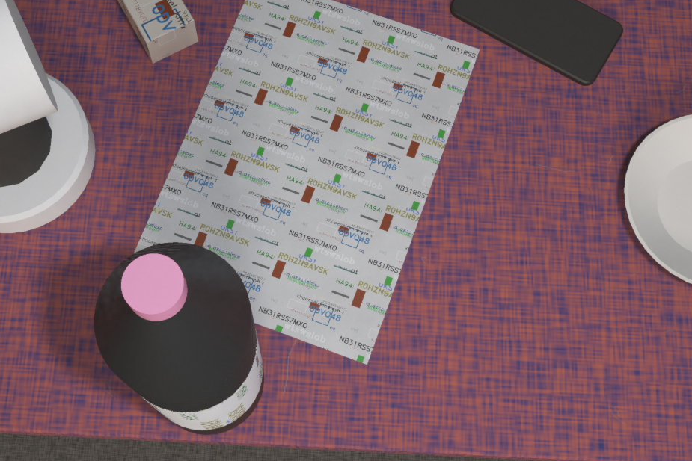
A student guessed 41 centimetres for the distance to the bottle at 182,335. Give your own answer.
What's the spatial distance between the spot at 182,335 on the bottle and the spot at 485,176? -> 39.8 centimetres.
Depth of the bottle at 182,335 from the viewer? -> 48.2 centimetres.
